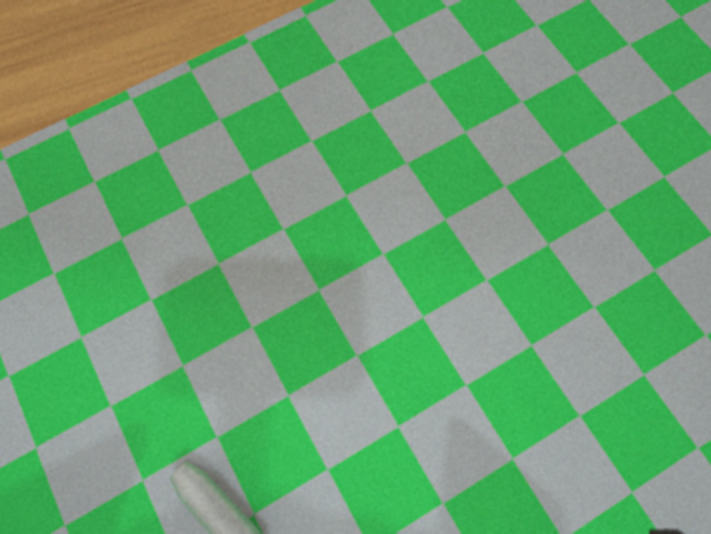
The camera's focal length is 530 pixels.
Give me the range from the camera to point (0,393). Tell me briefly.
I'd say 7.2 inches.
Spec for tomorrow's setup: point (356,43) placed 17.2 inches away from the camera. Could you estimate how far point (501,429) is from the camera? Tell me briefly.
7.2 inches, roughly.
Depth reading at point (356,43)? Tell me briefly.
Somewhere near 9 inches.
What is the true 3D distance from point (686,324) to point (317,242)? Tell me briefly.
Straight line: 5.4 inches.
